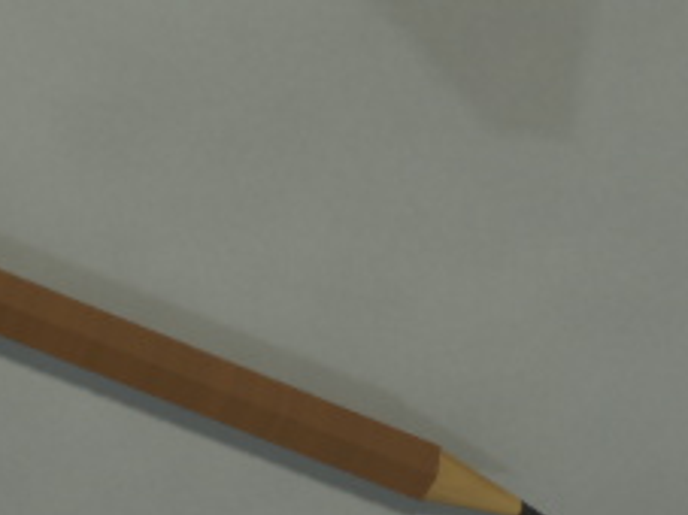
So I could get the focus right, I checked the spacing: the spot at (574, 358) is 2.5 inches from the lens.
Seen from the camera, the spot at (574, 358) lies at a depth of 2.5 inches.
